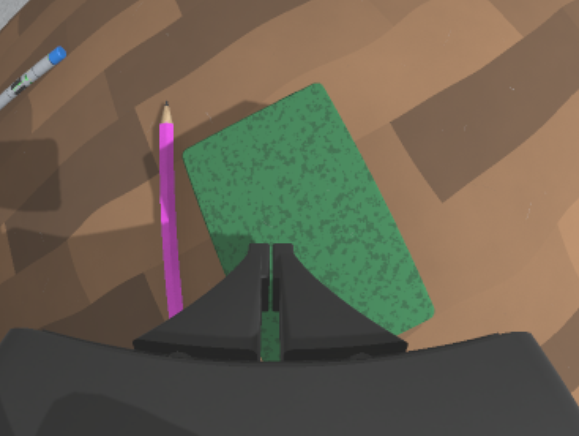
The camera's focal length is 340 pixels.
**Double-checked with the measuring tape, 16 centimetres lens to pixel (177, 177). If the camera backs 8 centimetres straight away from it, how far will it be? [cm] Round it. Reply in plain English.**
That comes to 24 centimetres.

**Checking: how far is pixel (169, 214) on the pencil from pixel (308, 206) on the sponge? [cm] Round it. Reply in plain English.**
The segment joining pixel (169, 214) on the pencil and pixel (308, 206) on the sponge has a length of 7 centimetres.

